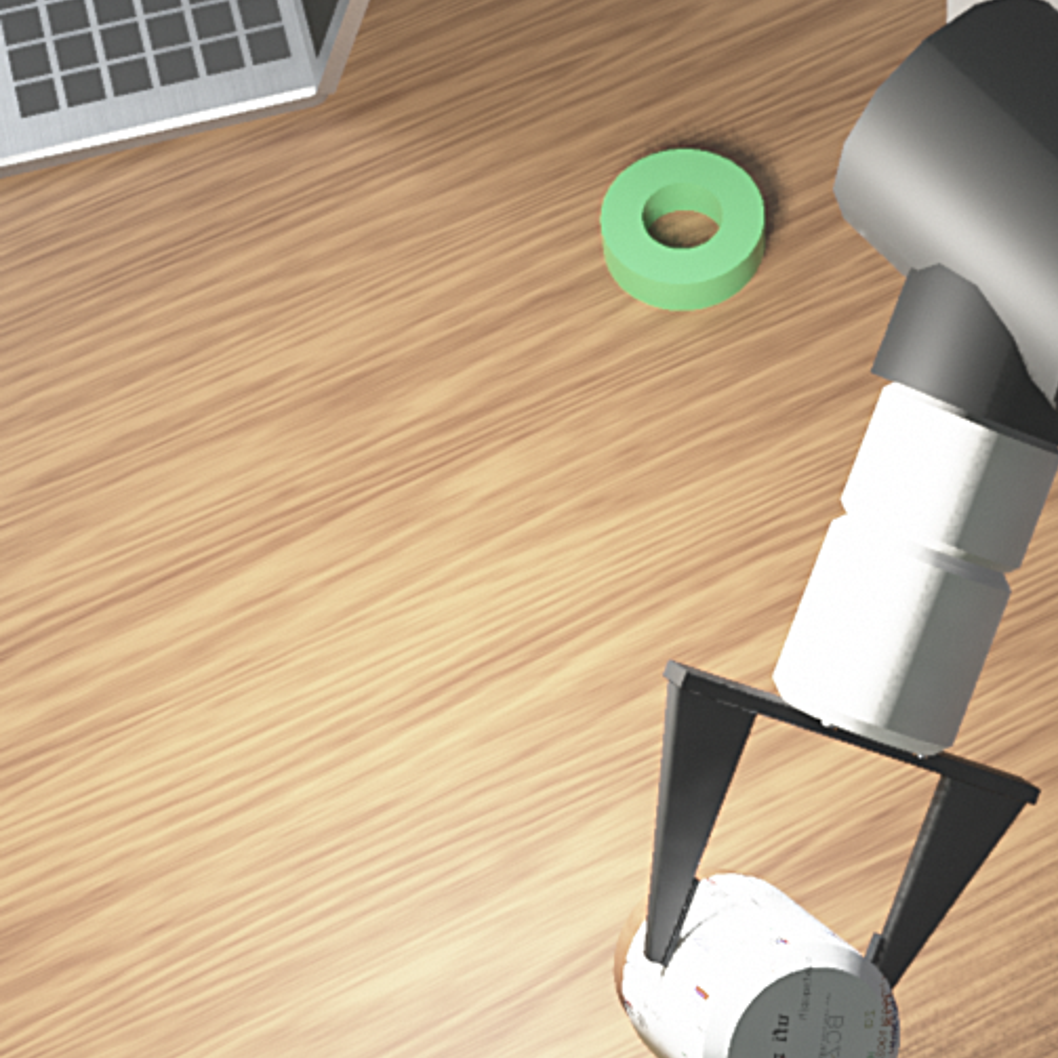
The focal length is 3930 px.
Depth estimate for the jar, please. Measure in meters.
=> ~1.2 m
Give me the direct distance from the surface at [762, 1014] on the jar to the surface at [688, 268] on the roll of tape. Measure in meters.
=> ~0.39 m
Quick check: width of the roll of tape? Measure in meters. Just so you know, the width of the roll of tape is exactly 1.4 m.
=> 1.4 m can't be right. It looks like about 0.06 m.
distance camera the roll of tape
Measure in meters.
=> ~1.53 m
